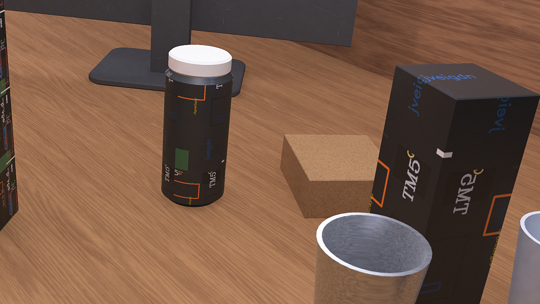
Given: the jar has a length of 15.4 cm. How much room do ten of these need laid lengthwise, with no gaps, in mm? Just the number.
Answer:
1540
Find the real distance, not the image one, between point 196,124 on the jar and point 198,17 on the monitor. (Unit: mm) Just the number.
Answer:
406
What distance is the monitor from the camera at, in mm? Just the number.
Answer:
943
